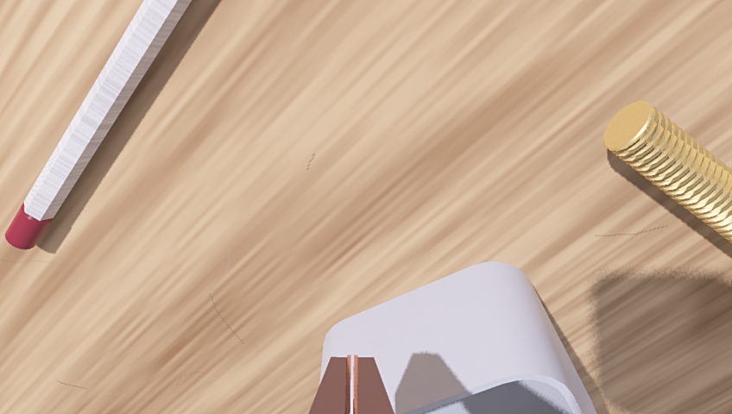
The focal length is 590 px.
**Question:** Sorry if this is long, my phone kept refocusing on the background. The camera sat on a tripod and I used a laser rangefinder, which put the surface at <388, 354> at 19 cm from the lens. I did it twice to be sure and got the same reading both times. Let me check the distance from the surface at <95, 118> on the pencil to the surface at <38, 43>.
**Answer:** approx. 2.6 cm

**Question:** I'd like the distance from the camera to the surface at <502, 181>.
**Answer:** approx. 18.7 cm

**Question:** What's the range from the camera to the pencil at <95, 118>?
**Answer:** approx. 16.7 cm

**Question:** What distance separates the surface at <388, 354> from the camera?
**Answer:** 19 cm

